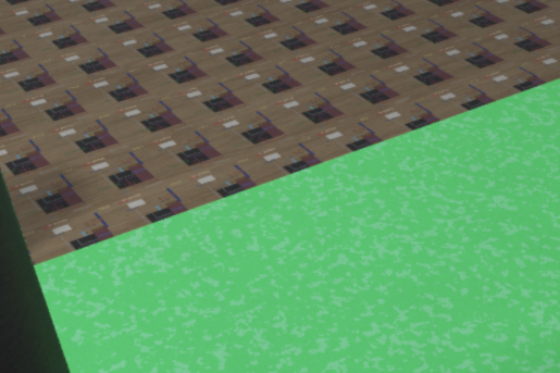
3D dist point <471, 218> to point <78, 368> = 15 inches
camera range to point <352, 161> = 39 inches
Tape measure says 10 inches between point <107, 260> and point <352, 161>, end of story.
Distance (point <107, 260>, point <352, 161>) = 10 inches
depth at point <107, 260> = 32 inches
